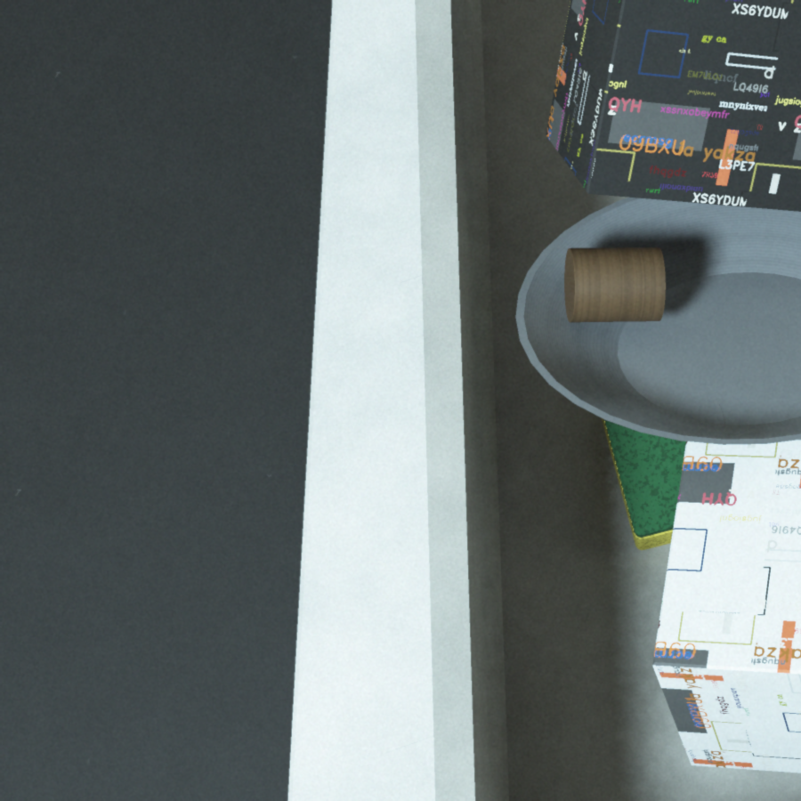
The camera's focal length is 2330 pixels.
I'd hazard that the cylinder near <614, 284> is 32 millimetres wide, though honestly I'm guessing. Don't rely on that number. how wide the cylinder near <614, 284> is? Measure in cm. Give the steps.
Depth ≈ 86.3 cm
Opposite edges: (564, 284), (665, 284)
Apparent size = 665 − 564 = 101 px
Physical size = depth × apparent size ÷ focal length = 86.3 × 101 ÷ 2330 = 3.7 cm
